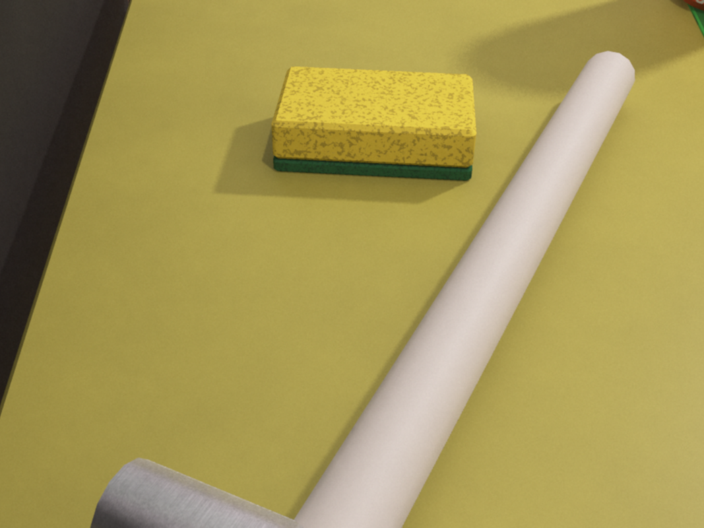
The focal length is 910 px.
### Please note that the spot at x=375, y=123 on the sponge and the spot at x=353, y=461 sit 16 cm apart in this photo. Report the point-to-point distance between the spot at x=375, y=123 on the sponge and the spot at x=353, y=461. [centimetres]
16 cm

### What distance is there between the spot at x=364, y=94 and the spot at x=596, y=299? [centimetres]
12.4 cm

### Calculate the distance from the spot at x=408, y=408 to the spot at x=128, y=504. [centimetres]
6.8 cm

